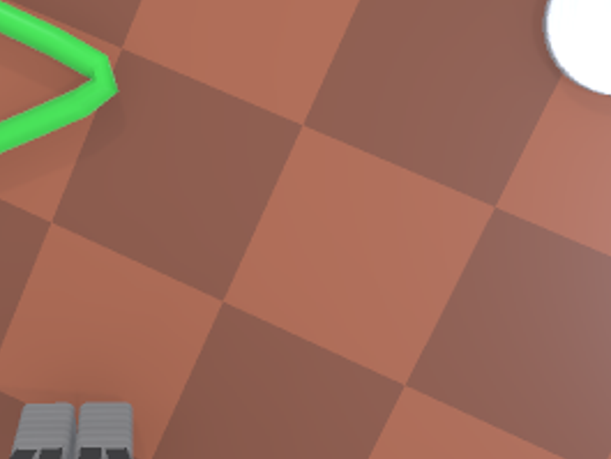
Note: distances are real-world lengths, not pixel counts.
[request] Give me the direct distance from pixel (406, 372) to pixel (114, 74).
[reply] I'd say 6.9 cm.
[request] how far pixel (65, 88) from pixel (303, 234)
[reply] I get 4.7 cm.
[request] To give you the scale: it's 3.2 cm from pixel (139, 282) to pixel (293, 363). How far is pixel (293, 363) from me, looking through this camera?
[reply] That's 15.6 cm.
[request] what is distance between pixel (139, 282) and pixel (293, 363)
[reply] The stated value is 3.2 cm.
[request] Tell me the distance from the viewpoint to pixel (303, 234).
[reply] It's 15.1 cm away.
